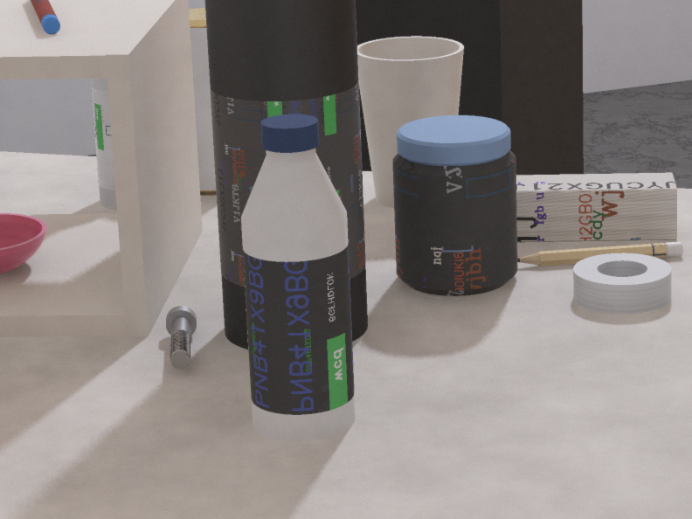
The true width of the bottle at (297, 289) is 55 millimetres.
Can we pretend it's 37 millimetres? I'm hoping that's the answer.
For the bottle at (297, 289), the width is 55 millimetres.
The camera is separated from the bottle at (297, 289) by 1070 millimetres.
